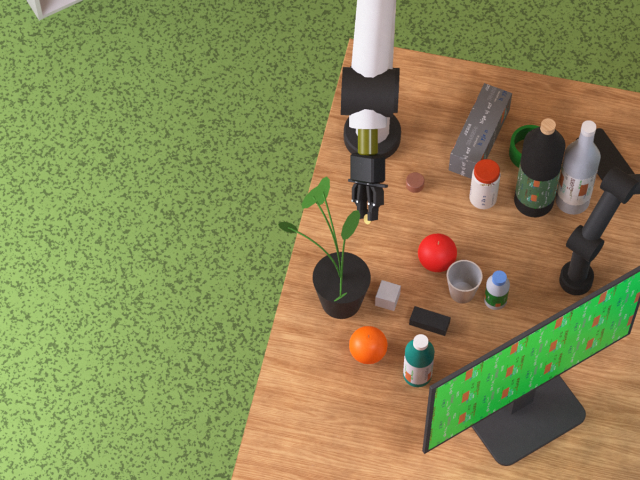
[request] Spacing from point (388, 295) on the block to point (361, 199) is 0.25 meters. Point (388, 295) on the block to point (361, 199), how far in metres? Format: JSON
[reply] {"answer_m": 0.25}
